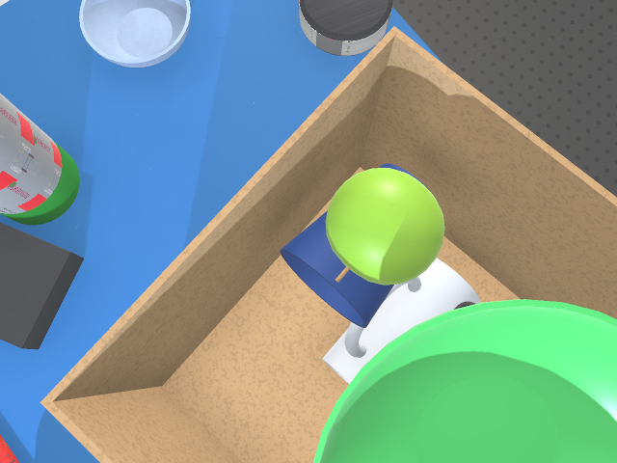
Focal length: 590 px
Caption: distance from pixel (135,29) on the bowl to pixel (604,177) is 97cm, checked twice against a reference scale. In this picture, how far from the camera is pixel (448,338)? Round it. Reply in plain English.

The camera is 22cm from pixel (448,338).

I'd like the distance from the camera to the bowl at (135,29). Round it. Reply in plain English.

The camera is 41cm from the bowl at (135,29).

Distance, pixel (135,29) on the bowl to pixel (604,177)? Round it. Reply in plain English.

97cm, going by the figure you gave.

